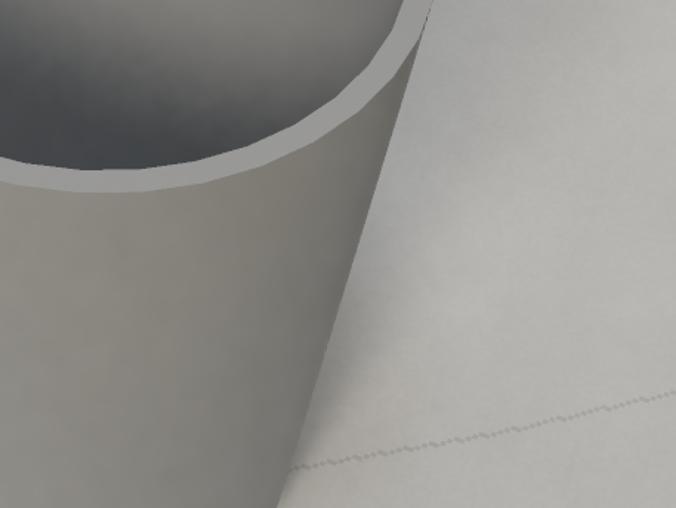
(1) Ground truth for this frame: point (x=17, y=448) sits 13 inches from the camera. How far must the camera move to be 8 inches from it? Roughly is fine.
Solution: 5 inches
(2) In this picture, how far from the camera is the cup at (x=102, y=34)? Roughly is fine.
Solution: 14 inches
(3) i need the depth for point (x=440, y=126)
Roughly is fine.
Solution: 17 inches
